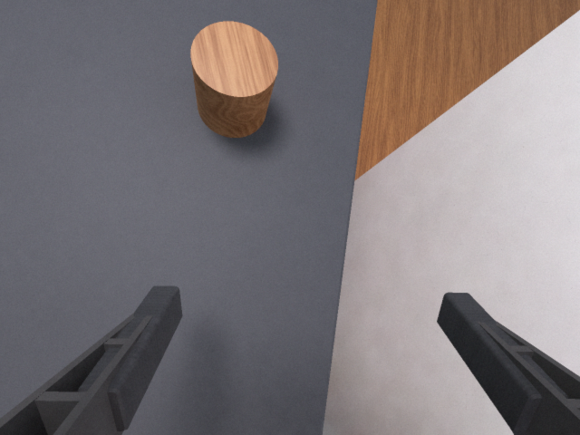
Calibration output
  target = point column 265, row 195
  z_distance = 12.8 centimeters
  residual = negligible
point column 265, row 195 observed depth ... 12.8 centimeters
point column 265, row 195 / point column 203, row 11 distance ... 9.4 centimeters
